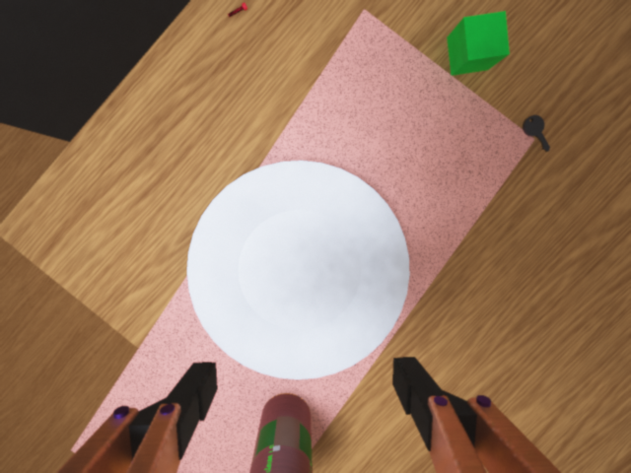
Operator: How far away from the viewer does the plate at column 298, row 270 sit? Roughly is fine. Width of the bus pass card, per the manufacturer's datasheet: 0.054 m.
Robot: about 0.33 m
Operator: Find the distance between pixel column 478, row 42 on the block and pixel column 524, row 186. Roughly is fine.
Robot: about 0.15 m
